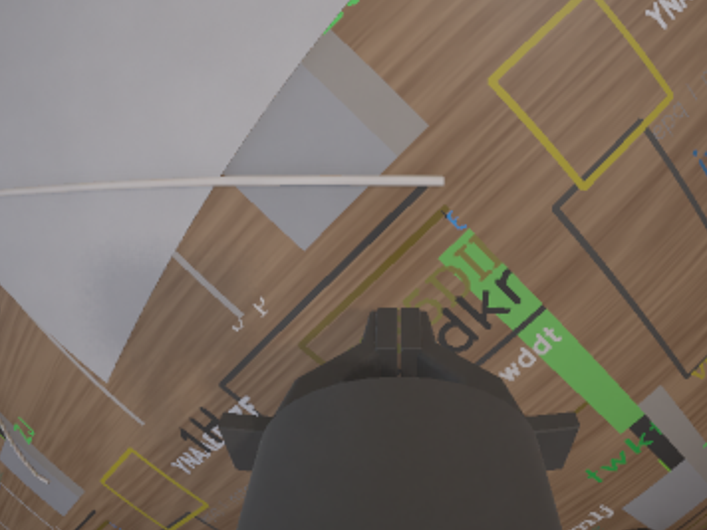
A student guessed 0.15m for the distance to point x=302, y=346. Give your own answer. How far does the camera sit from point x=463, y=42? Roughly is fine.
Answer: about 0.15m
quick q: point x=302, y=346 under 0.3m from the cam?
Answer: yes
